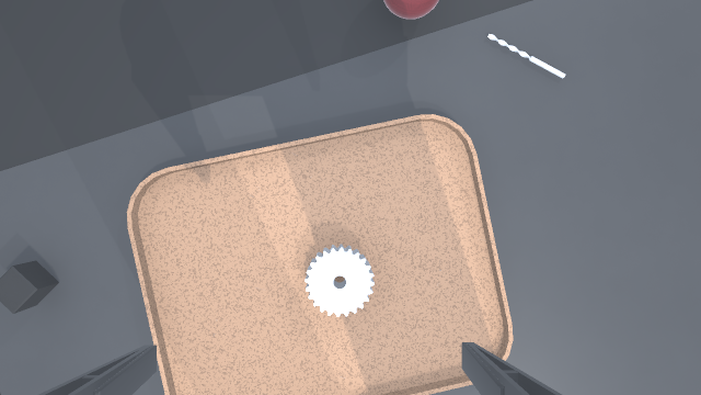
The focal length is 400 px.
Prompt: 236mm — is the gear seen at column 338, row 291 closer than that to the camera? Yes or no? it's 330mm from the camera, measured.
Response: No.

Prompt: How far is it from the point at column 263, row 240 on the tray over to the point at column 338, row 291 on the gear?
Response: Around 80mm.

